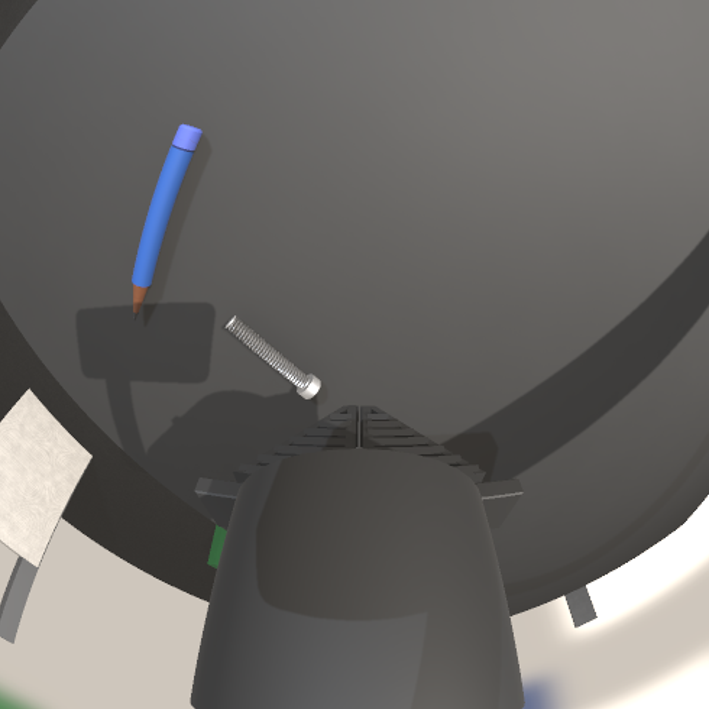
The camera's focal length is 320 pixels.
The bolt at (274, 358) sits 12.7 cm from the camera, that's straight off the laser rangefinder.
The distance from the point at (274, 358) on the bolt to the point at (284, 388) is 2.3 cm.
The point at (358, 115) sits 8.5 cm from the camera.
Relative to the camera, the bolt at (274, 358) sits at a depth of 12.7 cm.
